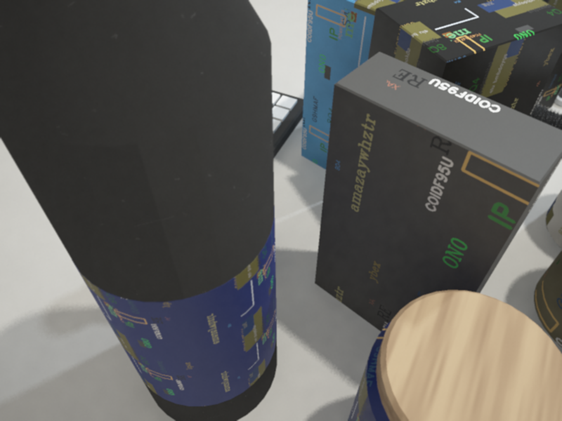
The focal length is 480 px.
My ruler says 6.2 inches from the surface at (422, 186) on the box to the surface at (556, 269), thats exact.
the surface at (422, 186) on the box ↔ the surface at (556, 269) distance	6.2 inches.
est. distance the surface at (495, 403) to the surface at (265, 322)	4.2 inches.
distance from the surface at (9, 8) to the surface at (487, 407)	7.8 inches.
